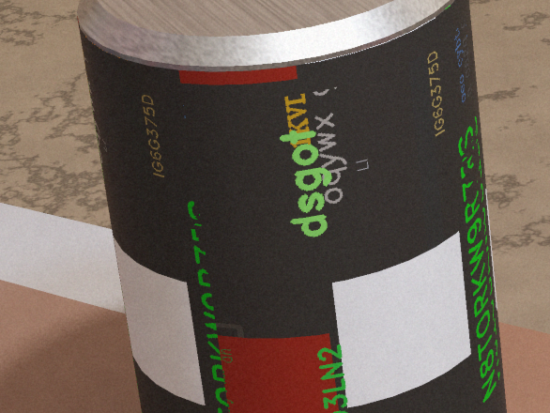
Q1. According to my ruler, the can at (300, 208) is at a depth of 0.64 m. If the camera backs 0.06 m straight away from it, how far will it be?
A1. 0.7 m

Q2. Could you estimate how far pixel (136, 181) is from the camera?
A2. 0.657 m

